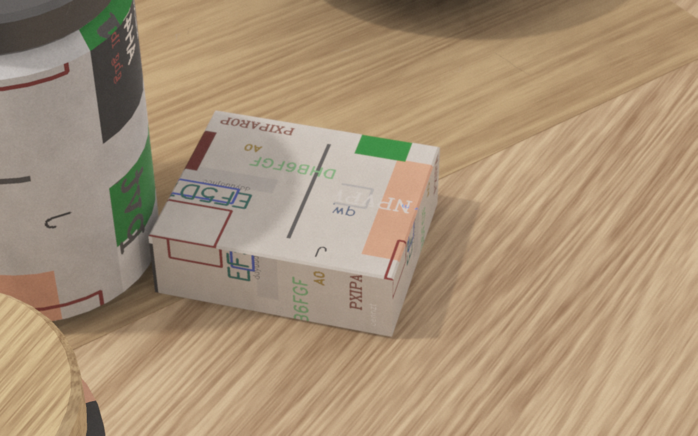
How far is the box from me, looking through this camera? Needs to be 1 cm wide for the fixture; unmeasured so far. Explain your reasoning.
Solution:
Physical size ≈ 9.4 cm
Endpoints: (170, 195), (423, 243)
Size in pixels = sqrt((423 - 170)^2 + (243 - 195)^2) = 258 px
Focal length ≈ 1590 px
Distance from the camera = focal length * physical size / size in pixels = 1590 * 9.4 / 258 = 57.9 cm
